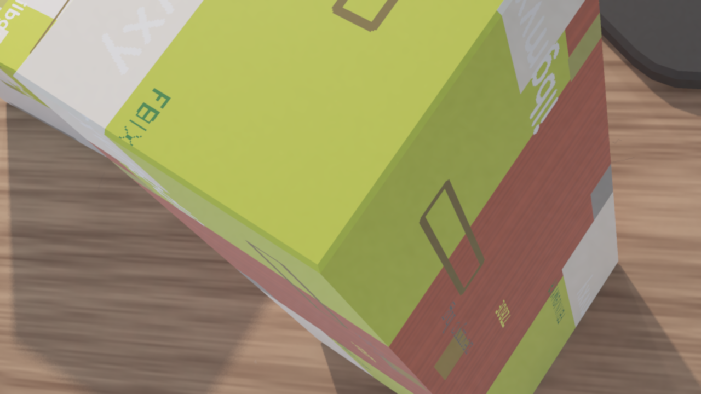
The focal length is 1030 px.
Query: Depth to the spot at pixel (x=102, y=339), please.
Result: 0.358 metres
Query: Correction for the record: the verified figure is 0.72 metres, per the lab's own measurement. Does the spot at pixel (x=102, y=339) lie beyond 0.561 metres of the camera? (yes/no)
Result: Yes
